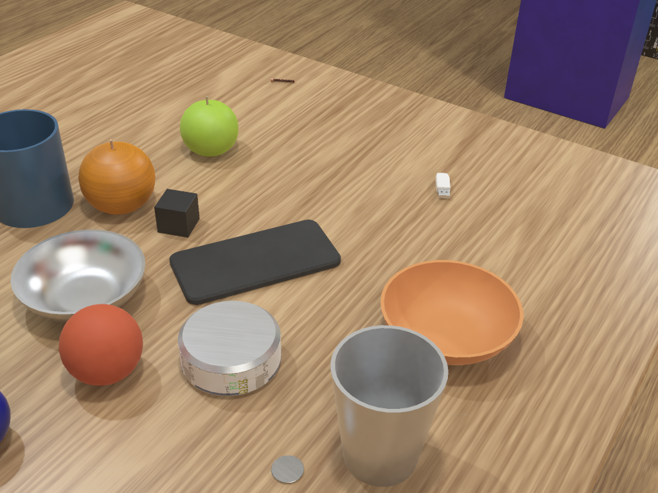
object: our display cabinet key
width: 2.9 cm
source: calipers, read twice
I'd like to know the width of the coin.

Looks like 2.4 cm.

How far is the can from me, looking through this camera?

Maybe 66.7 cm.

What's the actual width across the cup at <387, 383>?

7.3 cm, roughly.

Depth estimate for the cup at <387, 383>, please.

62.5 cm from the camera.

